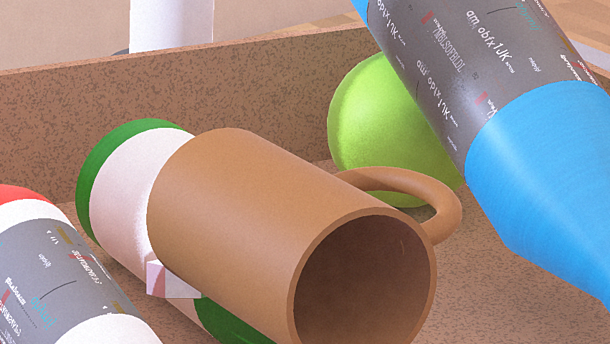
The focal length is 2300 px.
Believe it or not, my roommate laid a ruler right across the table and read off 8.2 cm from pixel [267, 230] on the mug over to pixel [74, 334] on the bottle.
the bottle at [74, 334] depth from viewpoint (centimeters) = 85.4
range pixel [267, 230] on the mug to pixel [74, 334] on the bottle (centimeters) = 8.2
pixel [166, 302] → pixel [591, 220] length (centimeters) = 19.8
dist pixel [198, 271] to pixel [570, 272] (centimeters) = 19.2
